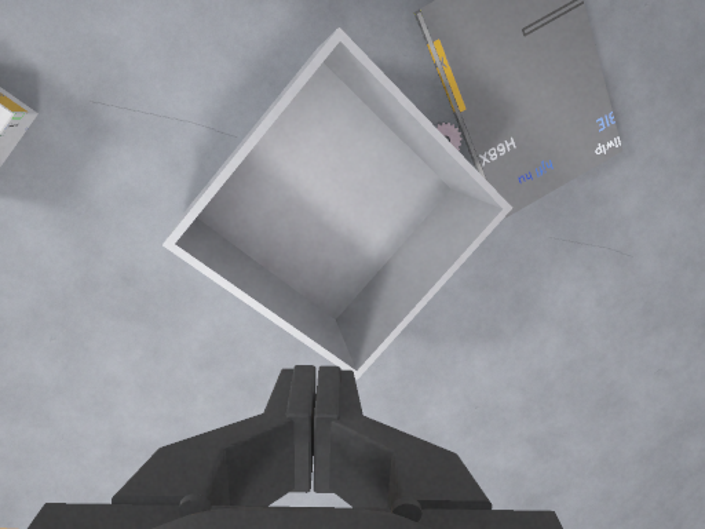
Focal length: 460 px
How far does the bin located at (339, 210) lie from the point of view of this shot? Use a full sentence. Along the camera's viewing axis, the bin located at (339, 210) is 37.7 cm out.
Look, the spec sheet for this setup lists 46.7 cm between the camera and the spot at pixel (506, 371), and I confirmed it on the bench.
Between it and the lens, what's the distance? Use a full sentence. The spot at pixel (506, 371) is at a depth of 46.7 cm.
